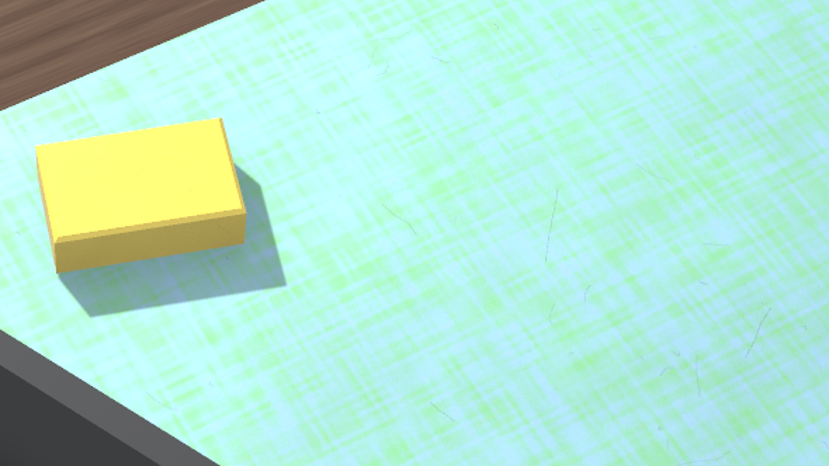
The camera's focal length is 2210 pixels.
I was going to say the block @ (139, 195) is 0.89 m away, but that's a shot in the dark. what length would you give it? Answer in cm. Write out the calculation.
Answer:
Depth: about 64.9 cm
Edges: (44, 209), (237, 179)
Size in the image = sqrt((237 - 44)^2 + (209 - 179)^2) = 195 px
Real size = depth * size in the image / focal length = 64.9 * 195 / 2210 = 5.7 cm
